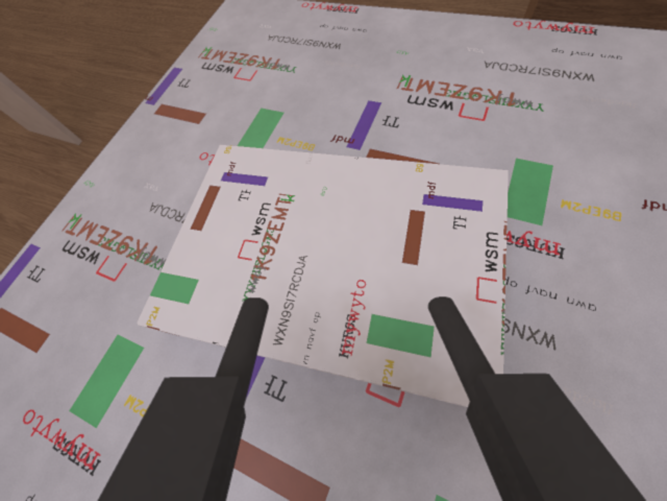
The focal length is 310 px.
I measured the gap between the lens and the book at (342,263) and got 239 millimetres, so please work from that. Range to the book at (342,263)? 239 millimetres.
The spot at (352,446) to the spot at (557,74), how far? 403 millimetres.
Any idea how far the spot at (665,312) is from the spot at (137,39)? 3243 millimetres.
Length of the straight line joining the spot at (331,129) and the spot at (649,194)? 289 millimetres.
